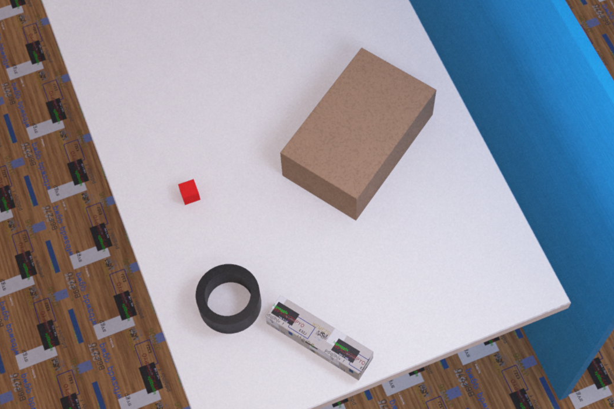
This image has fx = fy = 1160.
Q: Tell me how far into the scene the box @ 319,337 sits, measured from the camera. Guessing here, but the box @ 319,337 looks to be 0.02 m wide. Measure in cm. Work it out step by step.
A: True size ≈ 5.2 cm
Edges: (310, 351), (327, 323)
Apparent size = √((327 - 310)² + (351 - 323)²) = 33 px
Distance from the camera = focal length · true size / apparent size = 1160 · 5.2 / 33 = 182.8 cm
